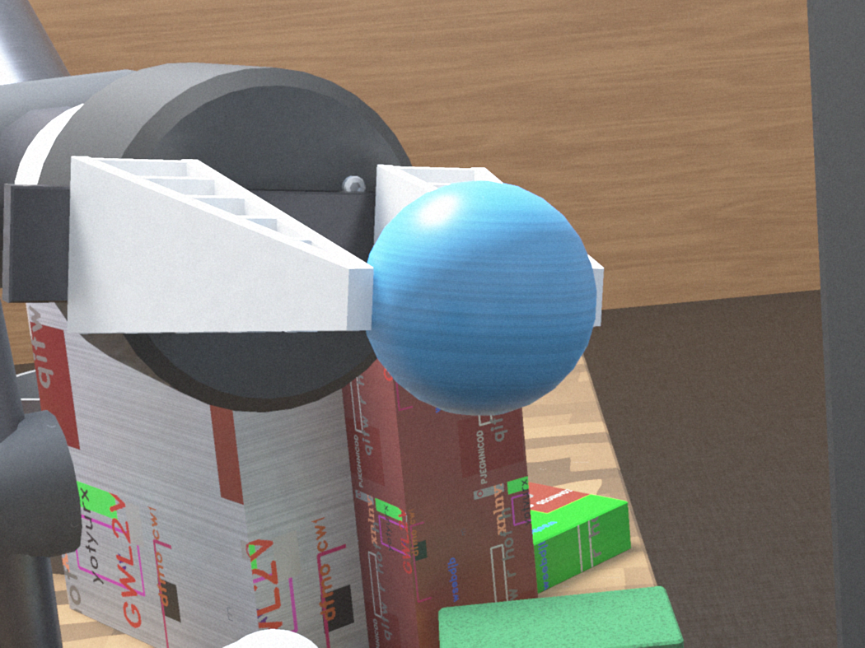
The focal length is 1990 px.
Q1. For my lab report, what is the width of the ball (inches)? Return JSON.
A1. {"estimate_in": 1.5}

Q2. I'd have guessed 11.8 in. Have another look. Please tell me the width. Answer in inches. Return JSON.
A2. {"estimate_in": 1.5}

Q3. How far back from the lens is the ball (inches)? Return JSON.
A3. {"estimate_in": 12.5}

